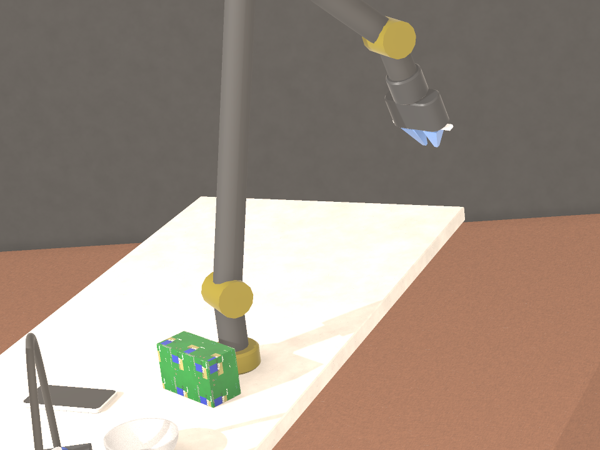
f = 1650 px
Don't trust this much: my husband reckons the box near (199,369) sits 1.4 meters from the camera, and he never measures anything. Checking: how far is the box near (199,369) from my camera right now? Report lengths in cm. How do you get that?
Actual size ≈ 9.6 cm
Edges: (188, 397), (209, 339)
Apparent size = √((209 - 188)² + (397 - 339)²) = 62 px
Distance from the camera = focal length · actual size / apparent size = 1650 · 9.6 / 62 = 255.5 cm
